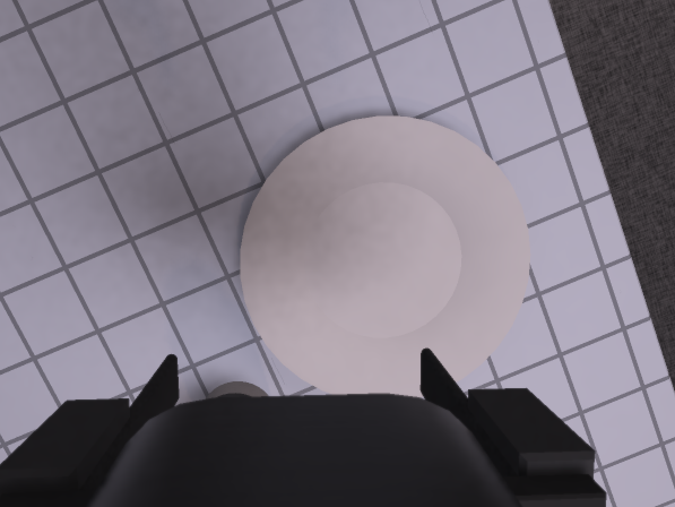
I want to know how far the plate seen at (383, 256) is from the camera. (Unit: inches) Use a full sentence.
Relative to the camera, the plate seen at (383, 256) sits at a depth of 10.8 inches.

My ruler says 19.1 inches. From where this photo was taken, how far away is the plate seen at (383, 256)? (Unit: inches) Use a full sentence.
The plate seen at (383, 256) has a depth from the camera of 19.1 inches.

